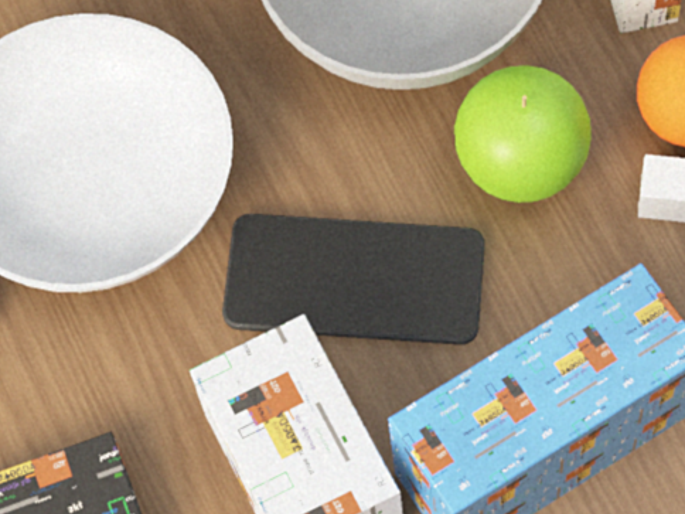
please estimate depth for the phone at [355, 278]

51.6 in

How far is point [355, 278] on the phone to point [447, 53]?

6.3 in

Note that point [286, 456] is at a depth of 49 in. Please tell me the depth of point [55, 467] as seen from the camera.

51.4 in

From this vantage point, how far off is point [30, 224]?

54.8 in

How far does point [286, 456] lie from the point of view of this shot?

49 in

